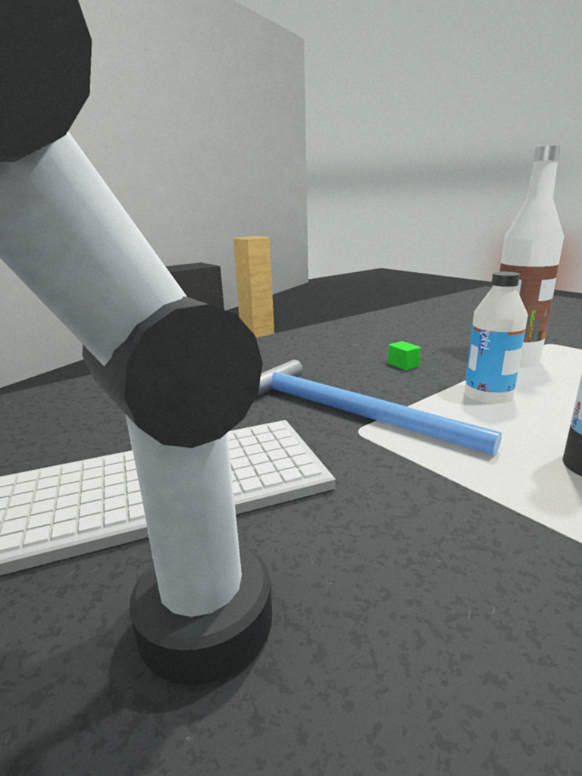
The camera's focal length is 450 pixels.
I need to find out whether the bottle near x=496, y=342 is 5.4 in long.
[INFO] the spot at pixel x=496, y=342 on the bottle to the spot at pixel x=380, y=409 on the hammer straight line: 6.6 in
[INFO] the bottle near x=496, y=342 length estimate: 6.3 in
